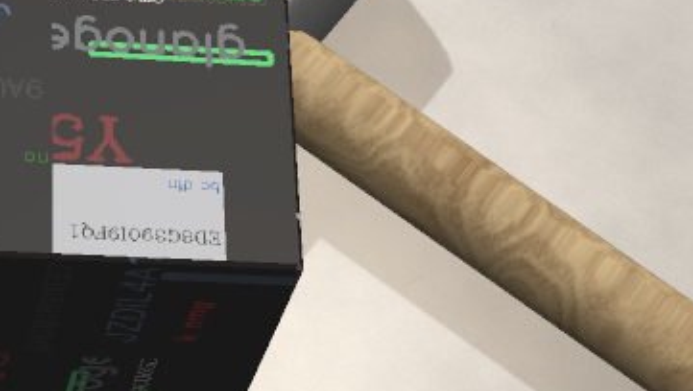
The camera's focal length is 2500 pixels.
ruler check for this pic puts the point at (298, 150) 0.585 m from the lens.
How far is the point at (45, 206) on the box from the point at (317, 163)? 0.183 m.
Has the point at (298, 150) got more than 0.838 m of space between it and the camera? No.
